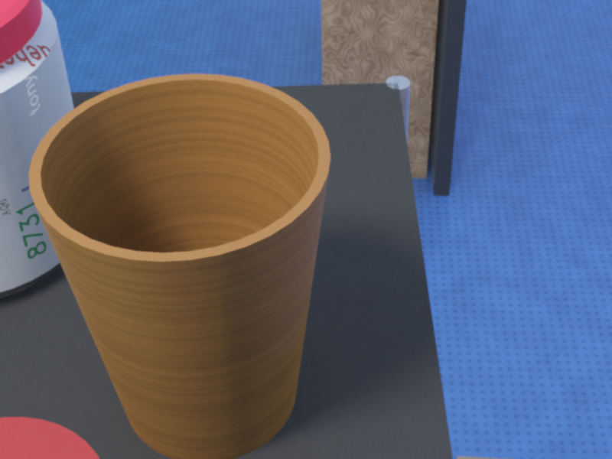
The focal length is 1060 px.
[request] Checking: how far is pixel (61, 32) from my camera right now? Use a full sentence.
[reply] The depth of pixel (61, 32) is 3070 millimetres.
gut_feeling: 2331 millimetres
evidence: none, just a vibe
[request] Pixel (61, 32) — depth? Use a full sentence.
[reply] Along the camera's viewing axis, pixel (61, 32) is 3070 millimetres out.
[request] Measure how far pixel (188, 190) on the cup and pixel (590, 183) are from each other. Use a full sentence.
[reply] Between pixel (188, 190) on the cup and pixel (590, 183), the distance is 2301 millimetres.
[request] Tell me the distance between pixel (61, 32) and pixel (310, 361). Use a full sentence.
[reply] The straight-line distance between pixel (61, 32) and pixel (310, 361) is 2877 millimetres.
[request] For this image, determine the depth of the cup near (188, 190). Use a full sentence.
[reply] The distance from the camera to the cup near (188, 190) is 325 millimetres.
